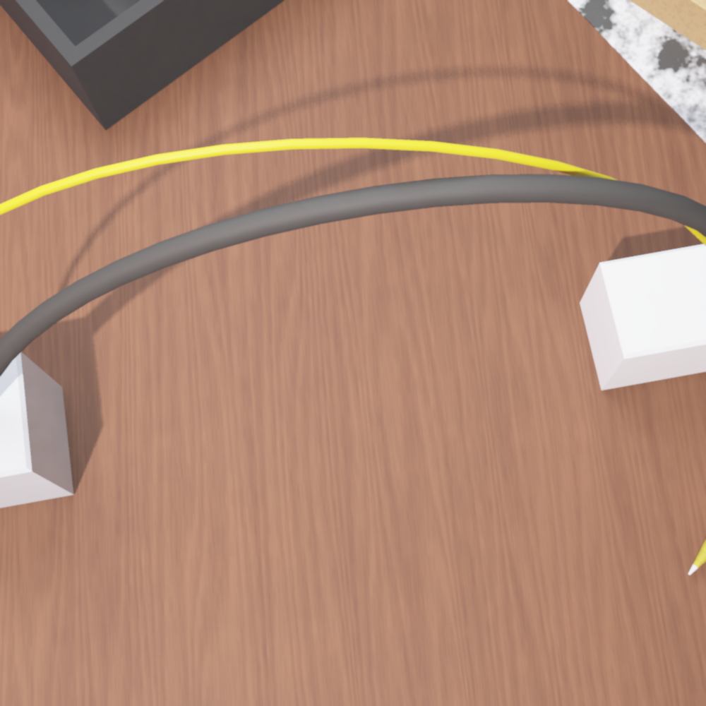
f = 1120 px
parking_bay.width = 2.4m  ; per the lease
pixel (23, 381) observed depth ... 0.561m.
